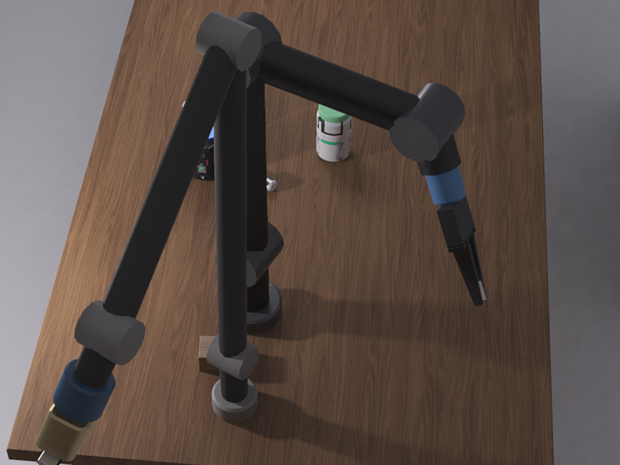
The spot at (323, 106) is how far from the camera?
2.59 m
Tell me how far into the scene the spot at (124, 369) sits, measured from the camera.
2.31 m
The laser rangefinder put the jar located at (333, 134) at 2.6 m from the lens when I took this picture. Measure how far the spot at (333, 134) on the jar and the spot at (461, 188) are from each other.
0.62 m
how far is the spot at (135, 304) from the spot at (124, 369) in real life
0.7 m
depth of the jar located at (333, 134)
2.6 m
